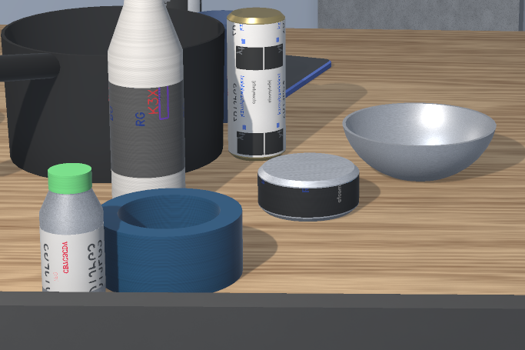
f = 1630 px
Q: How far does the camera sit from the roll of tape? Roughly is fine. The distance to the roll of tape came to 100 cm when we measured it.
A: 100 cm
